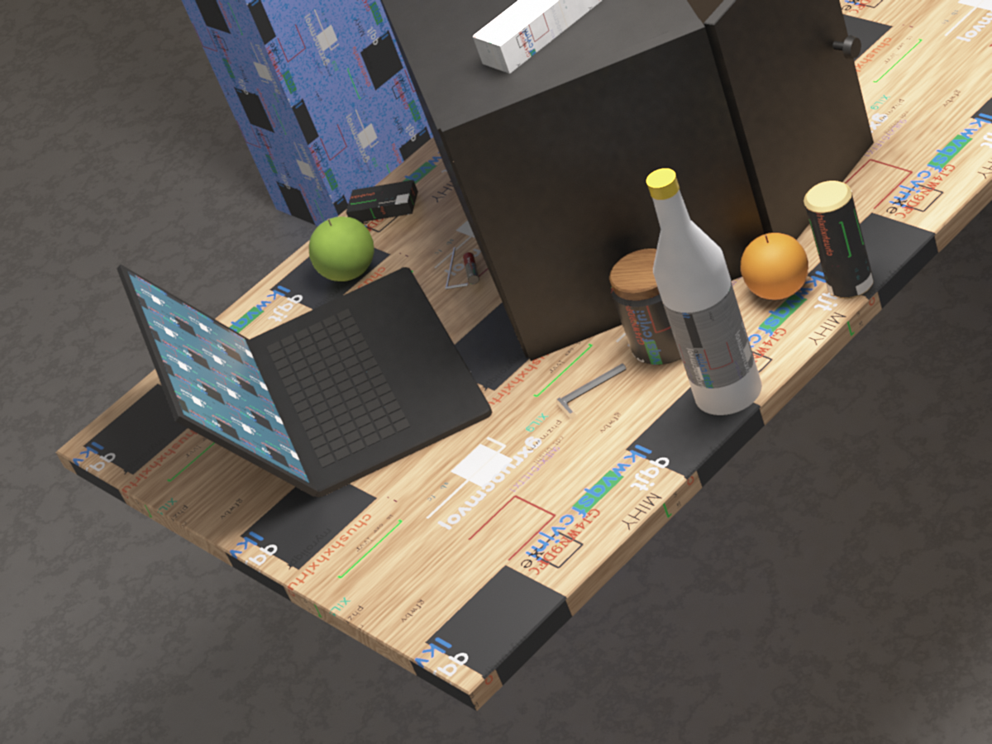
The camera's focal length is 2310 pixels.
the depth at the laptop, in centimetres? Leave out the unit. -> 277
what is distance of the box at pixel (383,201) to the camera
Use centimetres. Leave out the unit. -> 300
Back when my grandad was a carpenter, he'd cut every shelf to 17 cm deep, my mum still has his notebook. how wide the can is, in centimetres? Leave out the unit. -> 5
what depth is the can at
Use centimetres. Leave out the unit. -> 255
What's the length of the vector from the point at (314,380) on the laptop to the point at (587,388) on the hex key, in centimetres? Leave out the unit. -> 35
